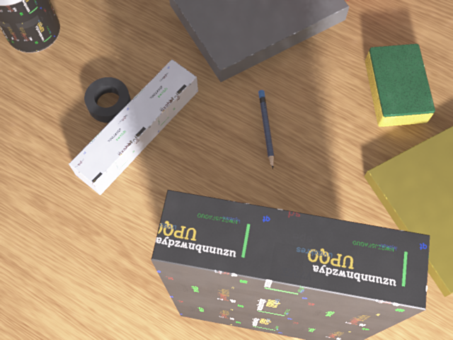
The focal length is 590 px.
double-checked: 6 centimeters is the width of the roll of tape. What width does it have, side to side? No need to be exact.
6 centimeters.
